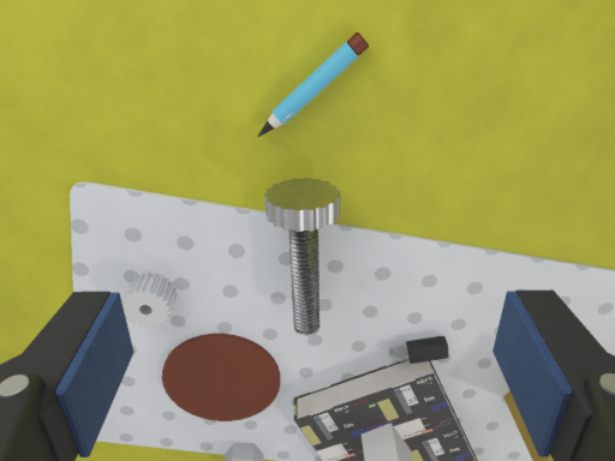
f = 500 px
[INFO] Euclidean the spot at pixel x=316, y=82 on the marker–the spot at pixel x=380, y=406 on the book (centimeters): 26.6
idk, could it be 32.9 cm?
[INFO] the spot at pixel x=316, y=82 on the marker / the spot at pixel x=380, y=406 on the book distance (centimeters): 26.6
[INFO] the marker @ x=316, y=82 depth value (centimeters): 29.8
